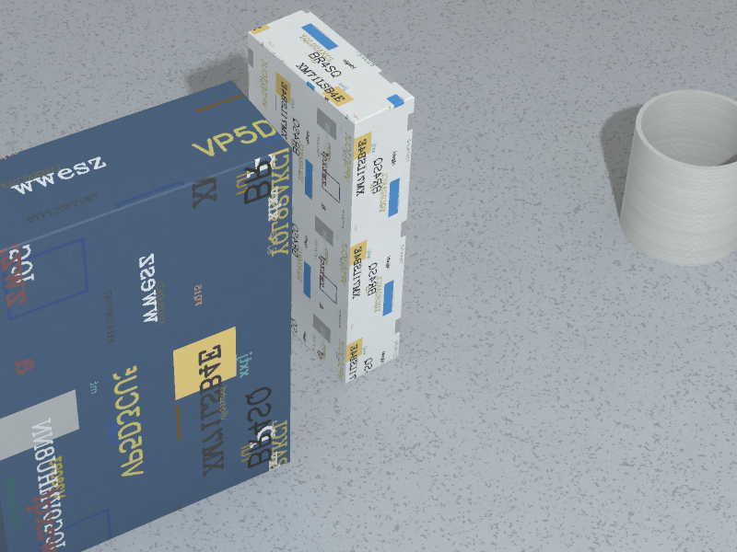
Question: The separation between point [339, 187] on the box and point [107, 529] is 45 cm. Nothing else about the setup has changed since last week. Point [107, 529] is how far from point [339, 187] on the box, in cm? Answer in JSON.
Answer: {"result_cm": 45}

